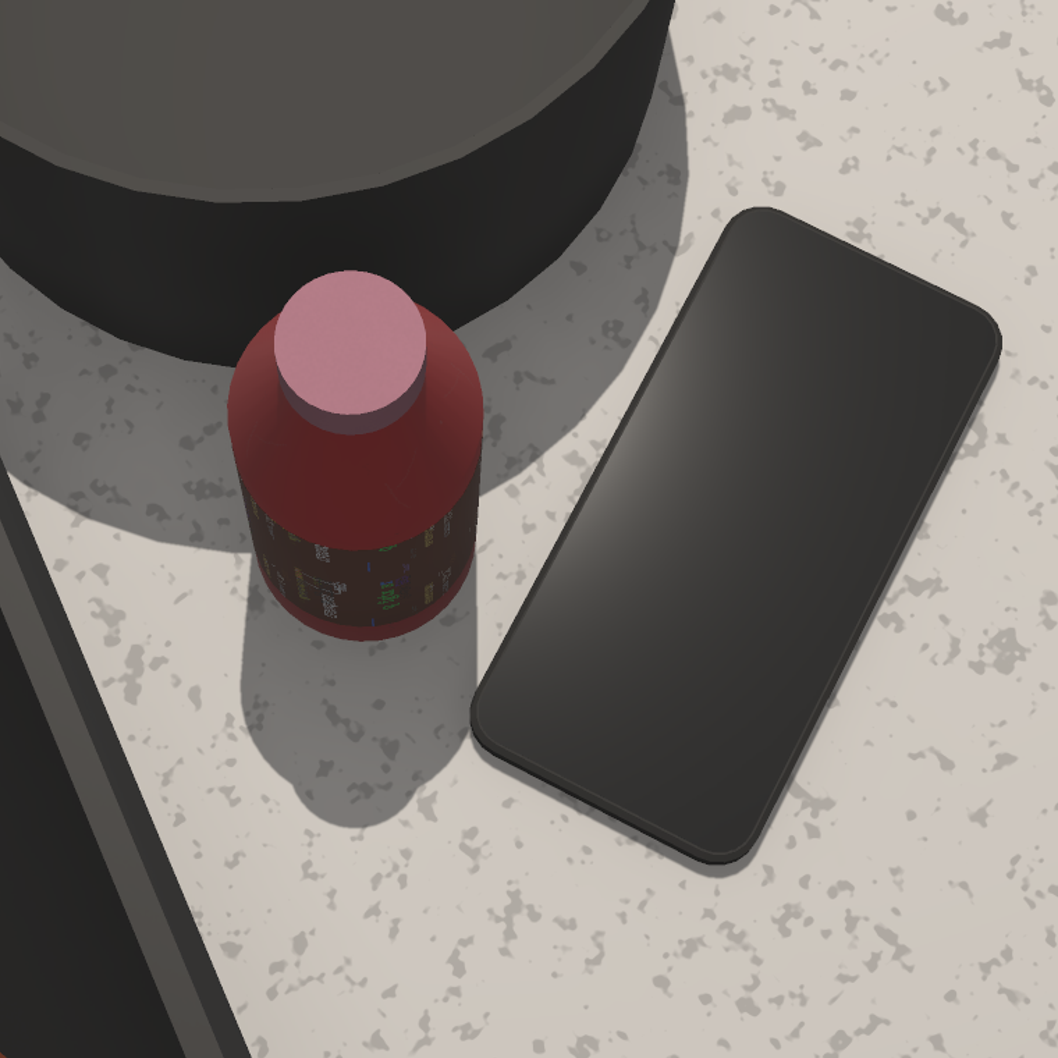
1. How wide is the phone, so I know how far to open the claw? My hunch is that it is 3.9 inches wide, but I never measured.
Around 2.9 inches.
